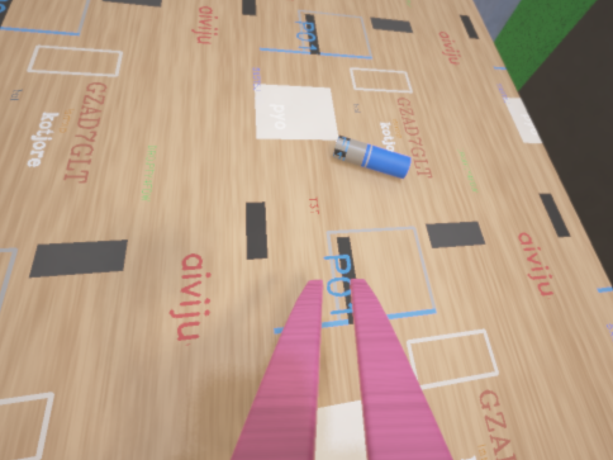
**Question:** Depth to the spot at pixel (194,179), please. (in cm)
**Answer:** 25.2 cm

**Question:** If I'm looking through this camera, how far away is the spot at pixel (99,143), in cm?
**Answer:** 26.1 cm

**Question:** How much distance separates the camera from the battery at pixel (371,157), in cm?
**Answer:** 25.2 cm

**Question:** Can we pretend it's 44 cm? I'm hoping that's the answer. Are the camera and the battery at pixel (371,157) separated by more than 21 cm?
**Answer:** yes

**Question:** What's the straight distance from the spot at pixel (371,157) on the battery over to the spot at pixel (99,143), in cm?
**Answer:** 22.8 cm

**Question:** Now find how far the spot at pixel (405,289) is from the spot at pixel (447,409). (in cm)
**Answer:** 9 cm

